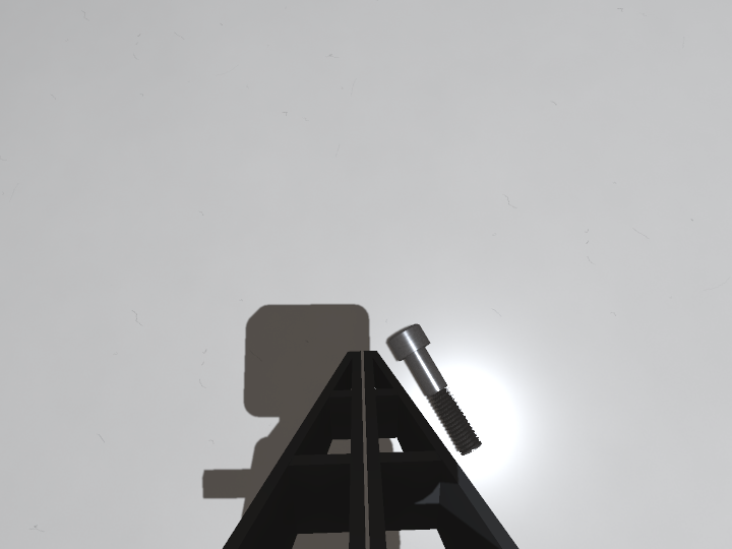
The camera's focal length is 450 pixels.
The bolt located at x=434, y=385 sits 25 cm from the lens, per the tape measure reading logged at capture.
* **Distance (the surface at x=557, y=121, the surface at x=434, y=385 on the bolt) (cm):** 19
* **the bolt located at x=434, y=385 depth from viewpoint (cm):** 25
